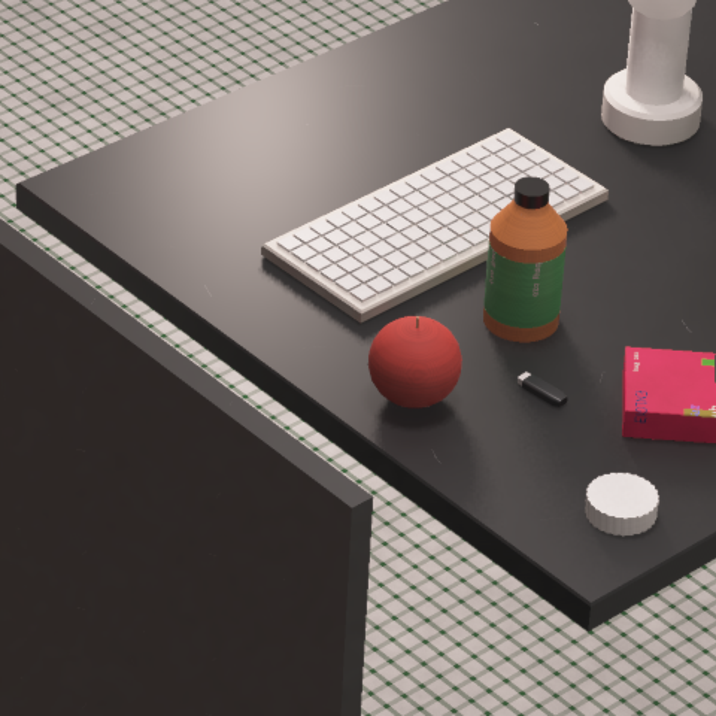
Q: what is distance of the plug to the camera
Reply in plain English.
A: The scene depth at the plug is 3.06 m.
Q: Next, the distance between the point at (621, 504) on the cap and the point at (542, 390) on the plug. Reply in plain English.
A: Taking depth into account, the point at (621, 504) on the cap and the point at (542, 390) on the plug are 0.17 m apart.
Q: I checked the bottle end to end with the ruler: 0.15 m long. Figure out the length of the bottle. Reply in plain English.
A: The longest visible dimension of the bottle is 0.15 m.
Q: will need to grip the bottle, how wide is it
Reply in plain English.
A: The width of the bottle is 0.06 m.
